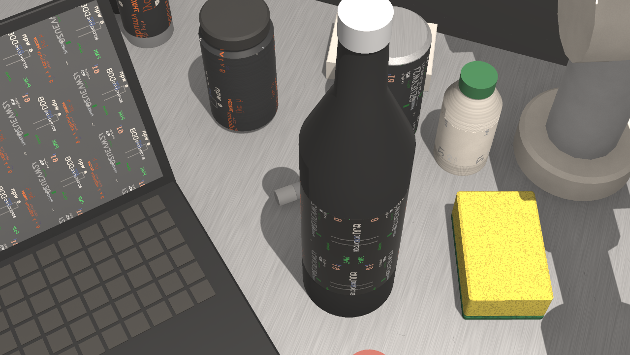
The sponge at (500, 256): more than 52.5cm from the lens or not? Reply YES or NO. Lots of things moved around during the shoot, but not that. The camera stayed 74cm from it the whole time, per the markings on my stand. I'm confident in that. YES
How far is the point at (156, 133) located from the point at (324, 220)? about 23.6cm
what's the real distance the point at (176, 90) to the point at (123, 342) about 29.6cm
